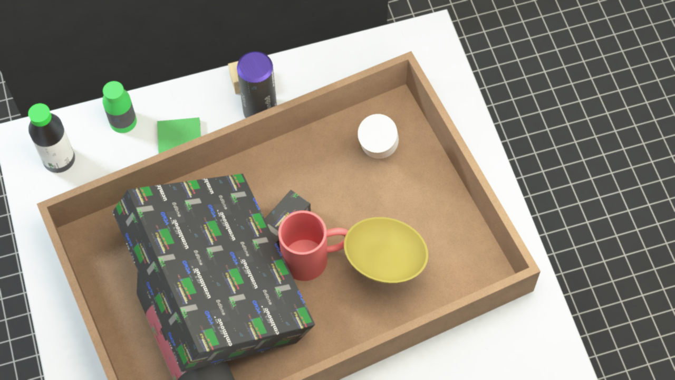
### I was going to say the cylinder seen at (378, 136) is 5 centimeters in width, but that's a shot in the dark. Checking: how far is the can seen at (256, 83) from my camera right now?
The range from the camera to the can seen at (256, 83) is 183 centimeters.

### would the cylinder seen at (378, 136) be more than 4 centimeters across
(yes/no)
yes

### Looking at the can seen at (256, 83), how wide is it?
The can seen at (256, 83) measures 5 centimeters across.

